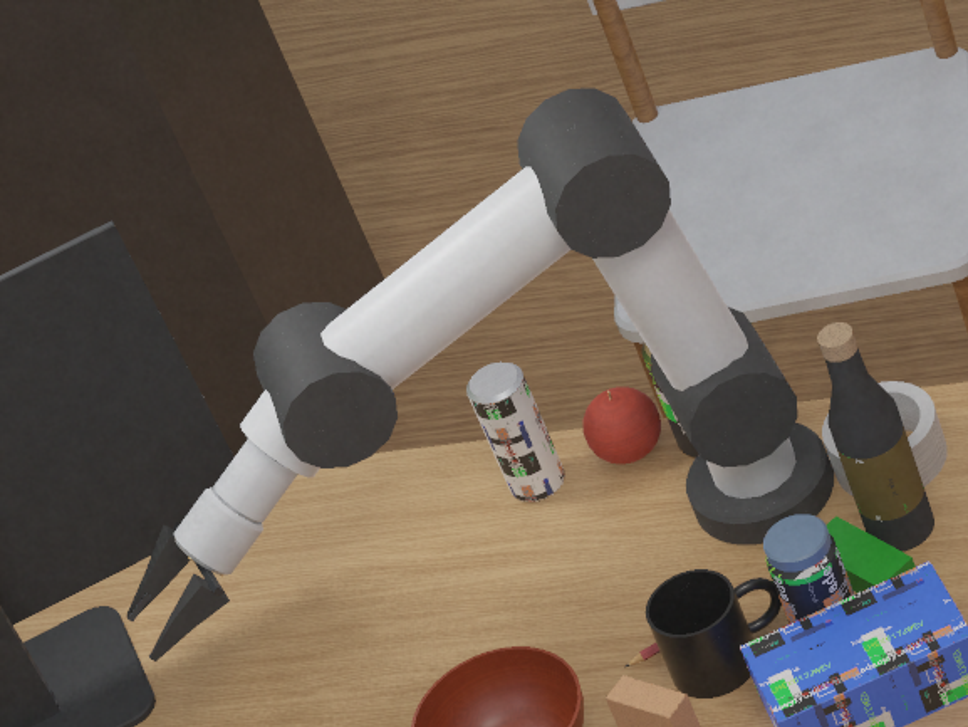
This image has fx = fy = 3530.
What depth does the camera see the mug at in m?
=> Depth: 2.93m.
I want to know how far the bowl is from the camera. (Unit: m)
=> About 3.03m from the camera.
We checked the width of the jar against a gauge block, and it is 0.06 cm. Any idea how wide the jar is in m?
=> Roughly 0.06m. The 0.06 cm figure must have the wrong number or unit.
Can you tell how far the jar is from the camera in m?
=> 2.9m or so.
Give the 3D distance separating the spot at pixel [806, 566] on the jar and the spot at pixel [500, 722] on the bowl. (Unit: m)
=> Roughly 0.32m.
